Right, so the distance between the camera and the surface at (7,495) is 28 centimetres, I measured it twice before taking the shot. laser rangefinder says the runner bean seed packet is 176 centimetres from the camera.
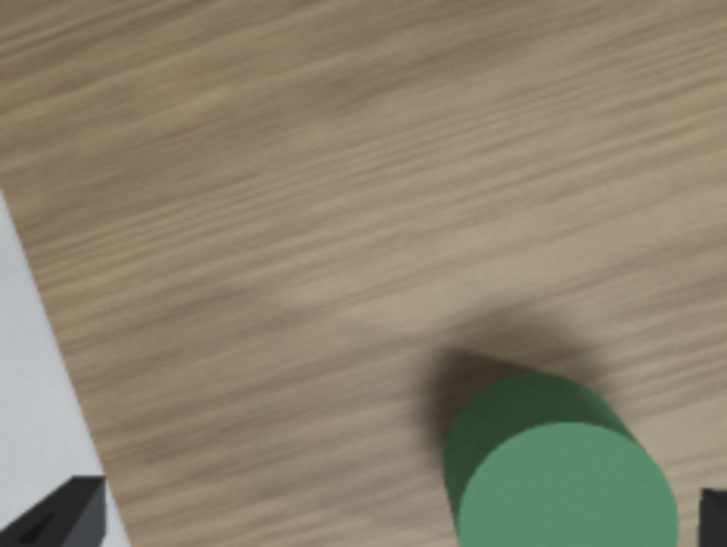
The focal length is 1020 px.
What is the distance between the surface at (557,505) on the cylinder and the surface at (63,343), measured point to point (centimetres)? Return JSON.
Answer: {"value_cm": 13.2}
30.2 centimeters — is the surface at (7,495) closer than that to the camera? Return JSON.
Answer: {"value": true}
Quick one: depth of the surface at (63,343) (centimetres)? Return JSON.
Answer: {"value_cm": 27.2}
